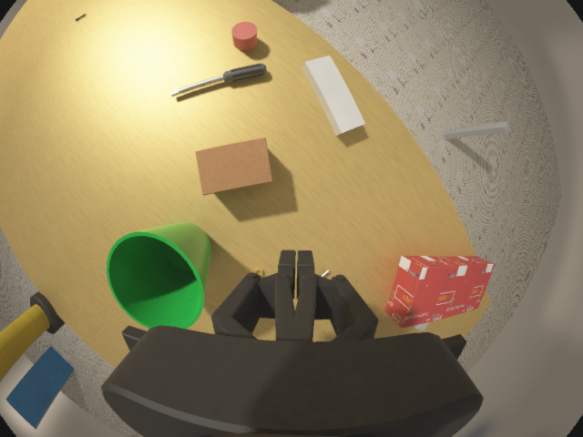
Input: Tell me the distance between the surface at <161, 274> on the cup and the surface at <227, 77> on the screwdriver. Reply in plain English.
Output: Somewhere around 0.232 metres.
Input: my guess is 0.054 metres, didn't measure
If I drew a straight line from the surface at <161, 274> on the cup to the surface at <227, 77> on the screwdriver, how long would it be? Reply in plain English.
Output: Close to 0.232 metres.
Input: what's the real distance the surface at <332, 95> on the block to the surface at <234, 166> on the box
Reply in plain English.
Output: Somewhere around 0.137 metres.
